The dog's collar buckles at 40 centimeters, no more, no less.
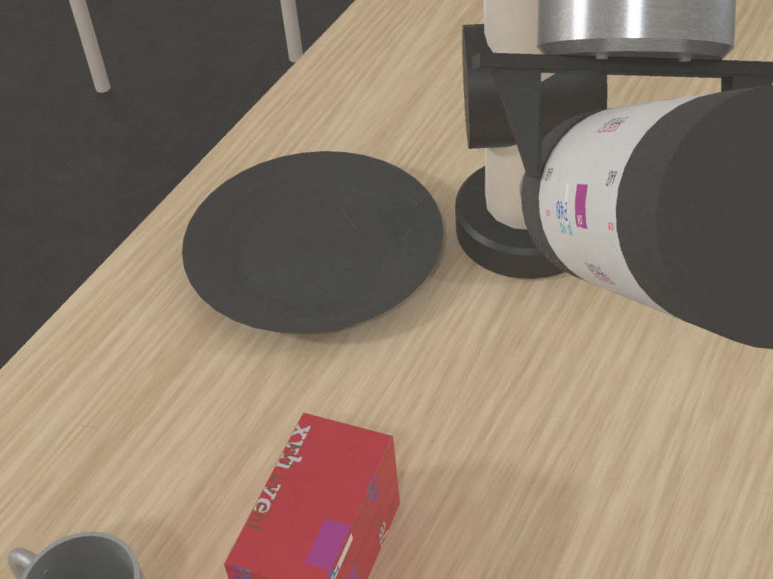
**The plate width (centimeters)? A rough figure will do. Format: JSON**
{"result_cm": 22}

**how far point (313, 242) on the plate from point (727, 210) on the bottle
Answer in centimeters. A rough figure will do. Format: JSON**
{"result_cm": 69}

